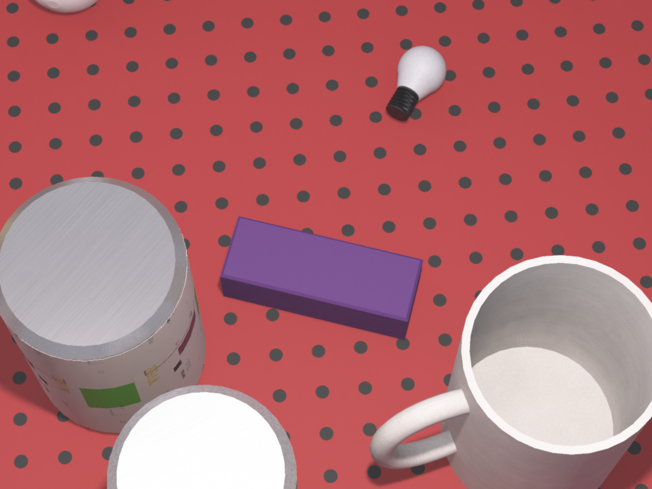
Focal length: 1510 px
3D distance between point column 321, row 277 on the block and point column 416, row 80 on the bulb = 0.11 meters
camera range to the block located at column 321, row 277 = 0.65 meters
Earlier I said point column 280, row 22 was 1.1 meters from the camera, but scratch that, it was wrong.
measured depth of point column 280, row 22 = 0.73 meters
